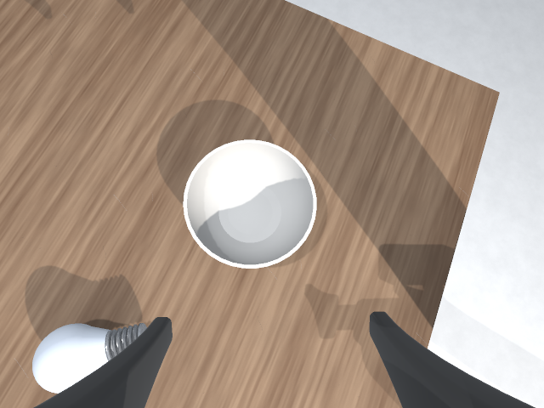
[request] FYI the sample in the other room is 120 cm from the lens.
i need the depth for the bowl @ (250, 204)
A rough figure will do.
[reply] Approximately 32 cm.
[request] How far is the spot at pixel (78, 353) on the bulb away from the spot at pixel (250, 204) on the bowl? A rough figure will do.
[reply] Approximately 18 cm.
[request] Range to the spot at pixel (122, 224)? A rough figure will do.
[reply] Approximately 31 cm.
